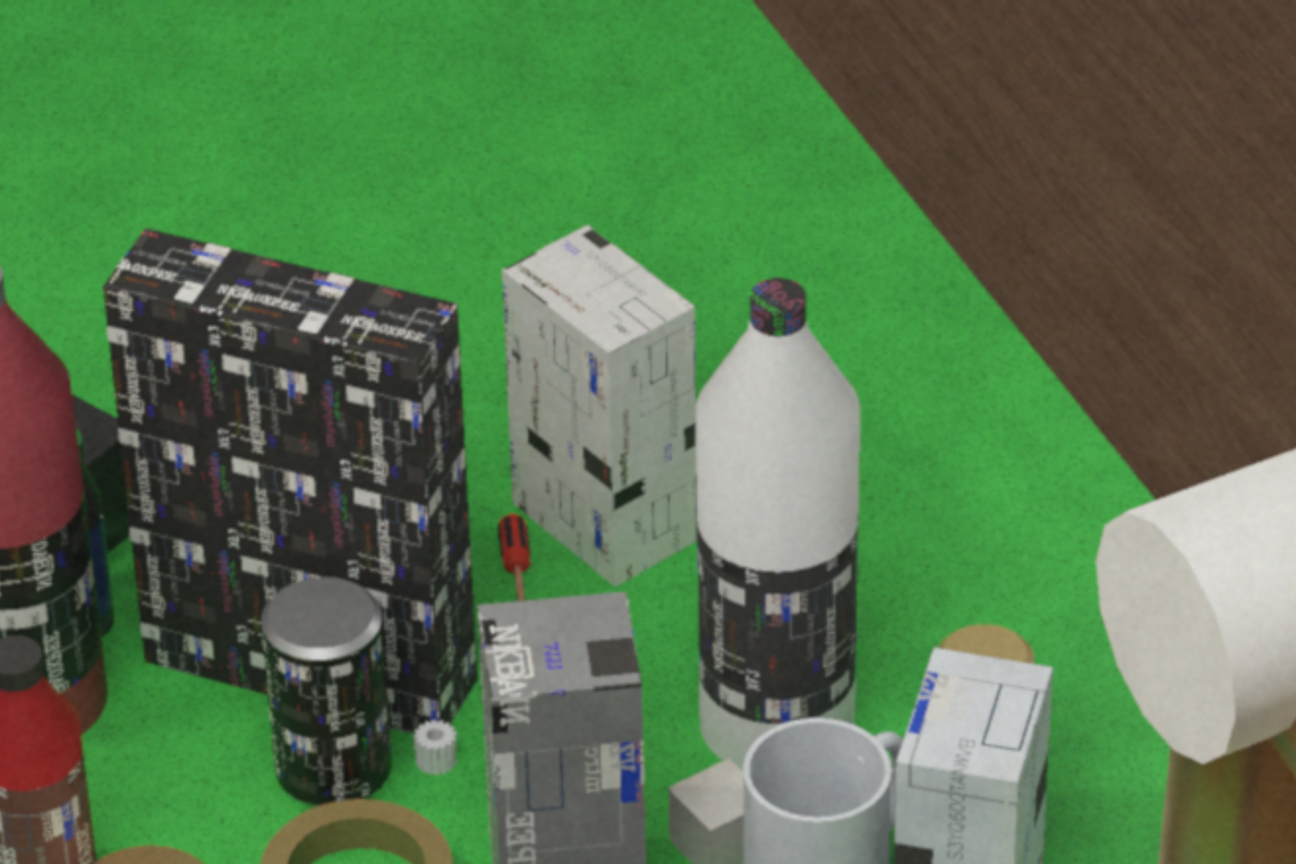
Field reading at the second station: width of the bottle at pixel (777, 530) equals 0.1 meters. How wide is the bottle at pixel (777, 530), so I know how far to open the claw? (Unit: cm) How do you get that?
True span = 10.0 cm, as given
So the width is 10.0 cm.
